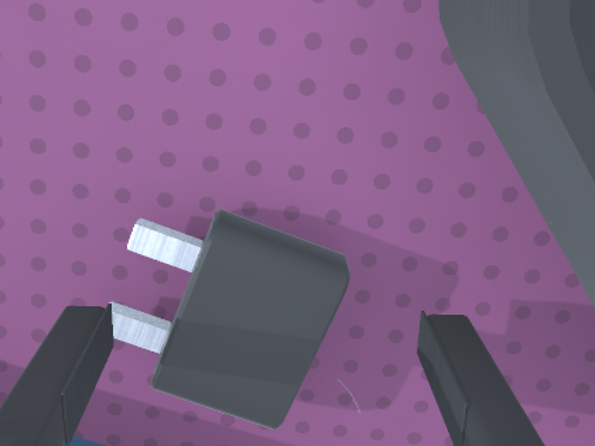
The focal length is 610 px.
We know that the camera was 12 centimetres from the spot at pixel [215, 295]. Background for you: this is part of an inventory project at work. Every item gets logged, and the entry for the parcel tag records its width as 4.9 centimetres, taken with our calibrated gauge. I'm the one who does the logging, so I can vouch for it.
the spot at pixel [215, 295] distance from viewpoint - 12 centimetres.
